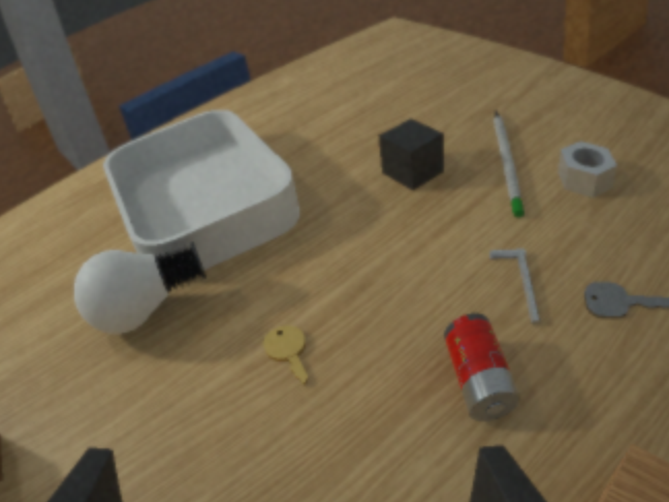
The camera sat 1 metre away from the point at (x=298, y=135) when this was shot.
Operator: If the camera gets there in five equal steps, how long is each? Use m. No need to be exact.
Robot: 0.2
